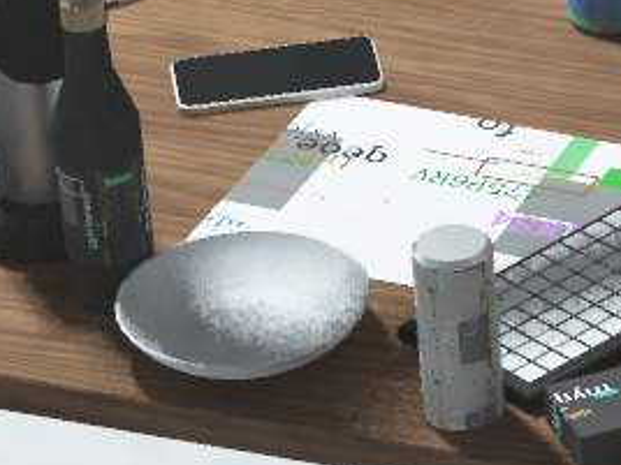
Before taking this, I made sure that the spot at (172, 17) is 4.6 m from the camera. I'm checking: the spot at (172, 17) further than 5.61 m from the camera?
No.
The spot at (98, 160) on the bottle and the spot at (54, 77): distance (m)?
I get 0.1 m.
